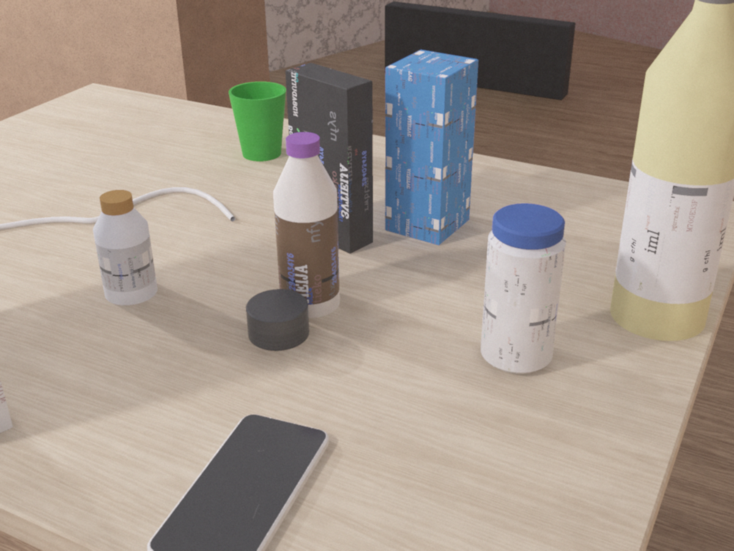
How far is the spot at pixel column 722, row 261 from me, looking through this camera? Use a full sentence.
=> The camera sees the spot at pixel column 722, row 261 at a depth of 37.1 inches.
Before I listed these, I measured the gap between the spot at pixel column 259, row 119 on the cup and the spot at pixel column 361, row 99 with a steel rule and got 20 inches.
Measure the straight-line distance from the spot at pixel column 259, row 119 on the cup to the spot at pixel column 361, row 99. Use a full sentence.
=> The direct distance between the spot at pixel column 259, row 119 on the cup and the spot at pixel column 361, row 99 works out to 20 inches.
